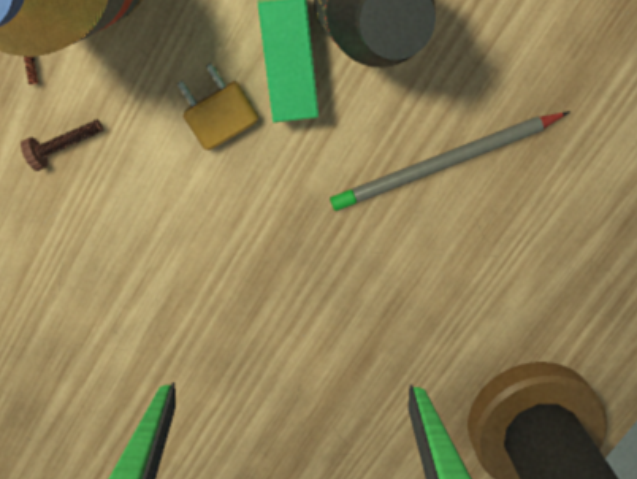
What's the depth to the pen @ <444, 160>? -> 17 in
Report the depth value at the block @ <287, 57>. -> 14.8 in
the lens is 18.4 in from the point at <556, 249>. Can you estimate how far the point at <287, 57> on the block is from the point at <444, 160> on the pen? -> 4.5 in
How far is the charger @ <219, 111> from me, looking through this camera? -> 15.9 in
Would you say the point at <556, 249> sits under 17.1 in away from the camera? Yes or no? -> no
